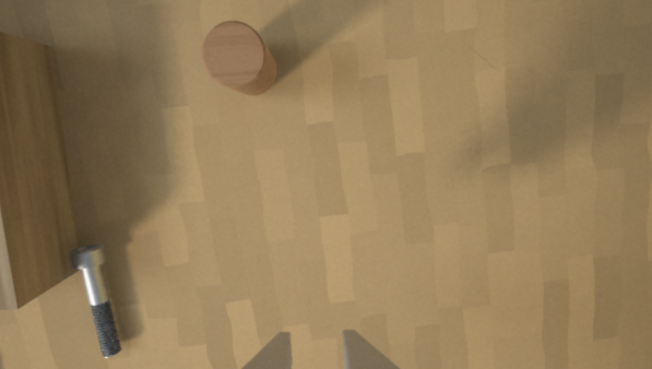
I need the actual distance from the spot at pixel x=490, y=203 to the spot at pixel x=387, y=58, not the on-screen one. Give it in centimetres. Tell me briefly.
Around 7.3 cm.

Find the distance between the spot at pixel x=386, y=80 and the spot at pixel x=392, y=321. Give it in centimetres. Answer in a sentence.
I get 10.3 cm.

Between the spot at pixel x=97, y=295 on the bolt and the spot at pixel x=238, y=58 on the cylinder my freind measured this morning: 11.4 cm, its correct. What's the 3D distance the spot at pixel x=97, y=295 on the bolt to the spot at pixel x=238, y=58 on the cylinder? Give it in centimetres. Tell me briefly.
11.4 cm

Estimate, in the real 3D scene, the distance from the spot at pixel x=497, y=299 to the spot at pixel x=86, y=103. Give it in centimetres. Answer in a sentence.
It comes to 18.9 cm.

